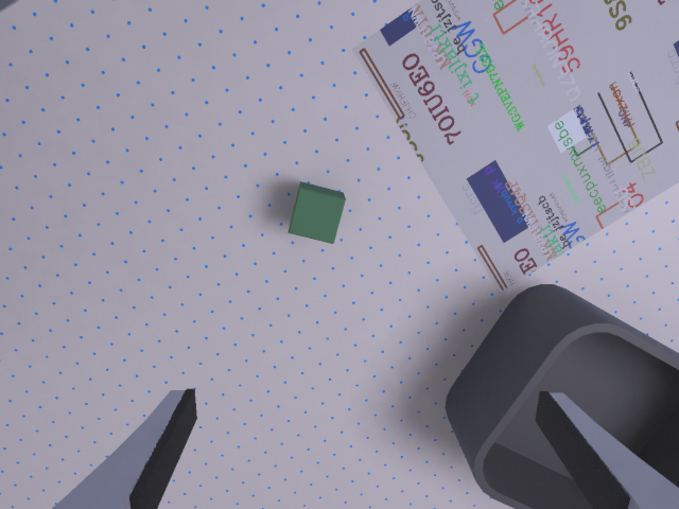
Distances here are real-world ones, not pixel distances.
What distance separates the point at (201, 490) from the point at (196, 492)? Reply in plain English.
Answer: Measured point to point, the point at (201, 490) and the point at (196, 492) are 0.004 metres apart.
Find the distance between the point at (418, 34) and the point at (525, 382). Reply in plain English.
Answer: The point at (418, 34) and the point at (525, 382) are 0.24 metres apart.
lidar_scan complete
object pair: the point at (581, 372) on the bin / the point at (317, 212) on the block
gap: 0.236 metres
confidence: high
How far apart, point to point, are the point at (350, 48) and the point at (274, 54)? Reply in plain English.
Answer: A straight line from the point at (350, 48) to the point at (274, 54) would be 0.046 metres long.
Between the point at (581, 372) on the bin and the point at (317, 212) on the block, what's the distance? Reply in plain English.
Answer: Taking depth into account, the point at (581, 372) on the bin and the point at (317, 212) on the block are 0.236 metres apart.
